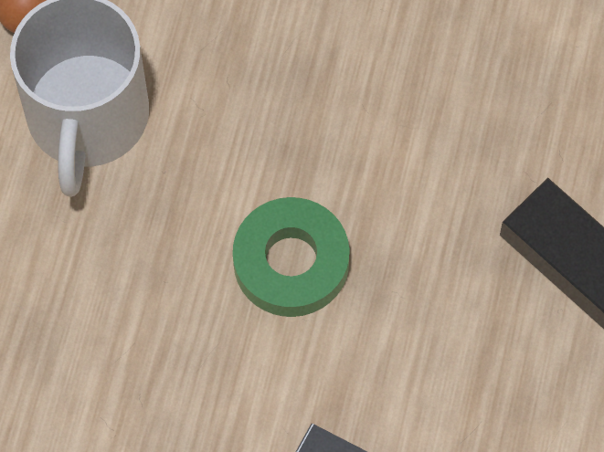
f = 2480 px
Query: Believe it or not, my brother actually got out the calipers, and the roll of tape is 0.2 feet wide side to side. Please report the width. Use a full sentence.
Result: The true width of the roll of tape is 0.2 feet.
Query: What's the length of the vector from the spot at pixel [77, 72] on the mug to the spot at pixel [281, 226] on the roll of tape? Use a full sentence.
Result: The distance from the spot at pixel [77, 72] on the mug to the spot at pixel [281, 226] on the roll of tape is 0.5 feet.
